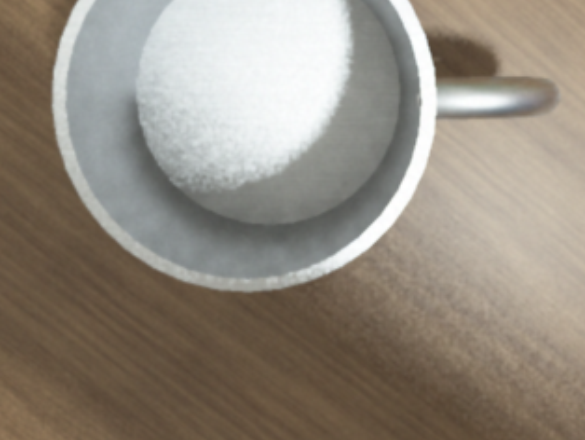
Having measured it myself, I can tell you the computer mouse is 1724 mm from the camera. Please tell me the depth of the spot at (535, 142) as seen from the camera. The camera is separated from the spot at (535, 142) by 290 mm.
